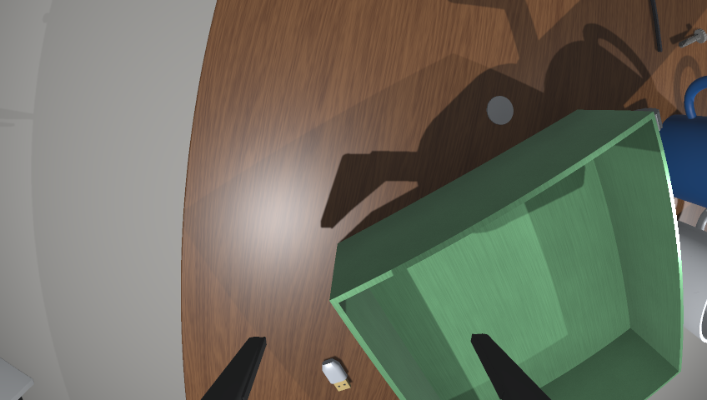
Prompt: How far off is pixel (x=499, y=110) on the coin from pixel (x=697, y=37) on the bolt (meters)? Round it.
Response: Roughly 0.25 m in a straight line.

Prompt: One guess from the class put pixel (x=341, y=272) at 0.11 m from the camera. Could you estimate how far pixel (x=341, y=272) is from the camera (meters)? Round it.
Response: Pixel (x=341, y=272) sits about 0.2 m away.

